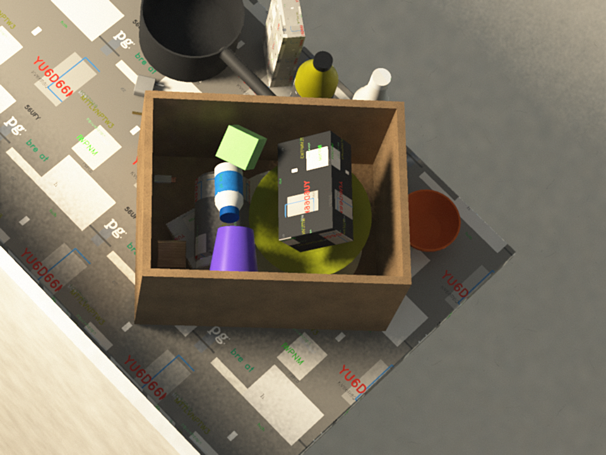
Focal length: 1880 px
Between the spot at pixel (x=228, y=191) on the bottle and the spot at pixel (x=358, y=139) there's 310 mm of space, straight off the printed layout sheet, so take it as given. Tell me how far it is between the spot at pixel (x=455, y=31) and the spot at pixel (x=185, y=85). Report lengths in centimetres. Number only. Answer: 142
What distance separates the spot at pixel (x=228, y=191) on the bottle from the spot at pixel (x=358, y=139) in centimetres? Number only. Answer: 31
